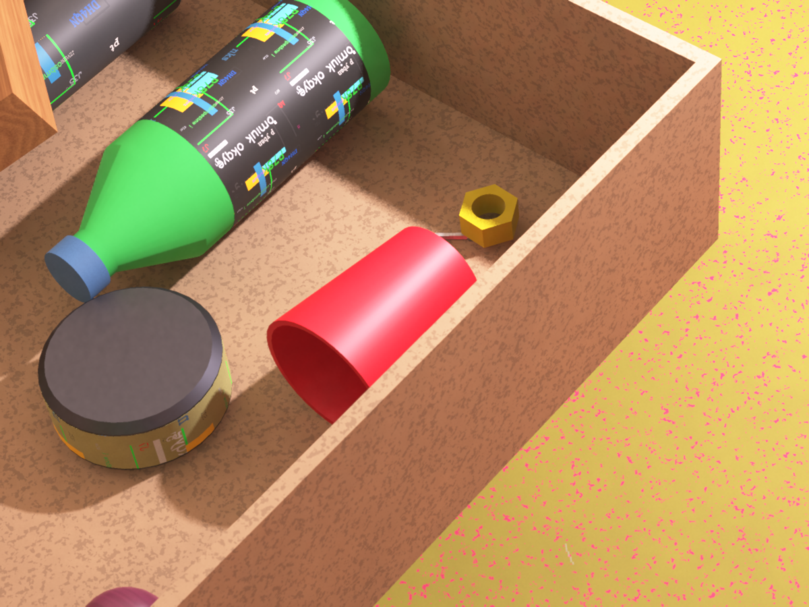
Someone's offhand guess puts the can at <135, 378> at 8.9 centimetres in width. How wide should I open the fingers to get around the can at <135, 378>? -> ~8.3 centimetres
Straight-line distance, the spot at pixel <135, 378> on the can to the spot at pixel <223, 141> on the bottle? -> ~12.4 centimetres
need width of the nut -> ~2.8 centimetres
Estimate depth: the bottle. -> ~100.2 centimetres
